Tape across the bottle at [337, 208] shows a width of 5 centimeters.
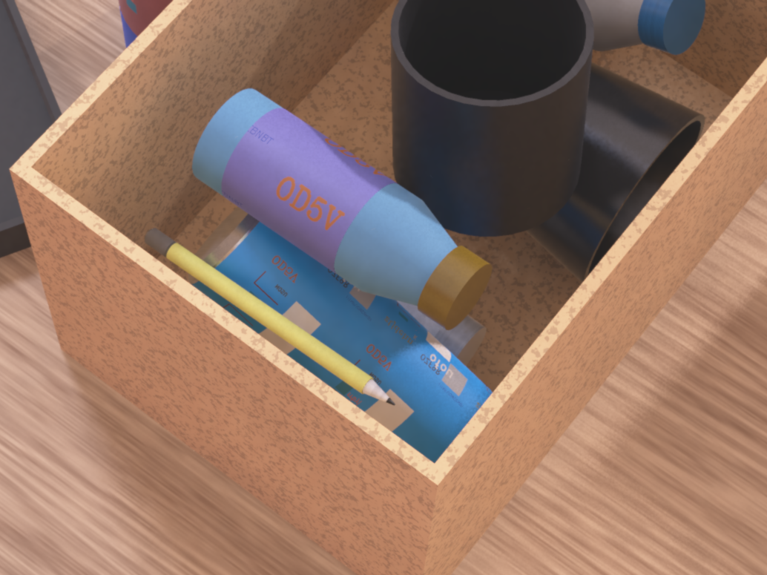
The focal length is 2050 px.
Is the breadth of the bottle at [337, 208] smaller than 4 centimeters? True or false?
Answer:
False.
